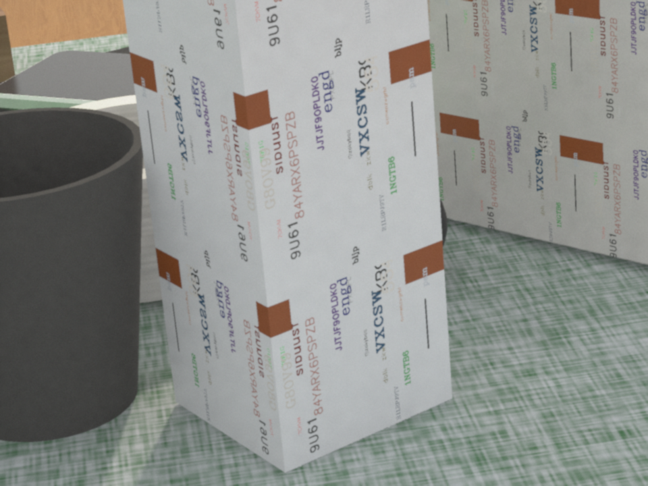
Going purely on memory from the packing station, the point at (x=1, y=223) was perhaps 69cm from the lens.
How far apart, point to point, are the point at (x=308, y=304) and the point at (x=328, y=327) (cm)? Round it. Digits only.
1

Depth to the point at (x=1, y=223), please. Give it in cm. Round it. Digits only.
54

